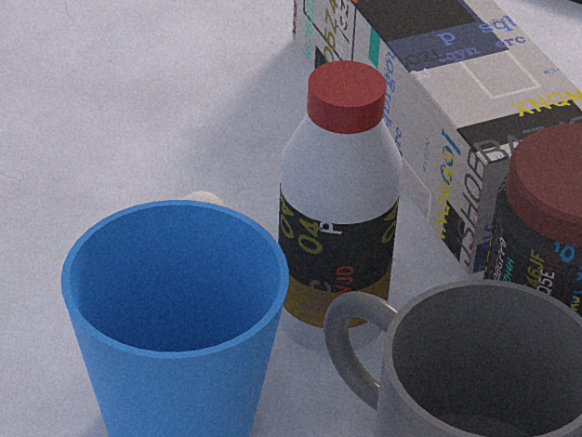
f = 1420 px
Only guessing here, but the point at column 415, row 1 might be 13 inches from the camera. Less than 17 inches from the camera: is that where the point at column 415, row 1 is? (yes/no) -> No
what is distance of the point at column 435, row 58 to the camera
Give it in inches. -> 26 inches
